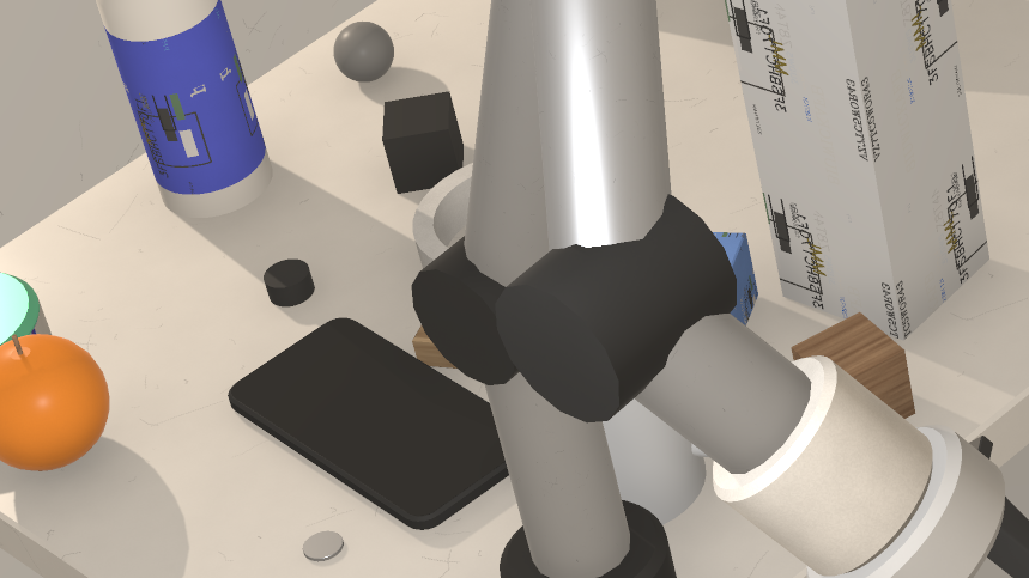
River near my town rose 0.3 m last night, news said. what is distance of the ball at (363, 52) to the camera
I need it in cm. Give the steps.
True size ≈ 3.1 cm
Edges: (333, 52), (393, 52)
Size in the image = 393 - 333 = 60 px
Focal length ≈ 3500 px
Depth = focal length * true size / size in the image = 3500 * 3.1 / 60 = 180.8 cm
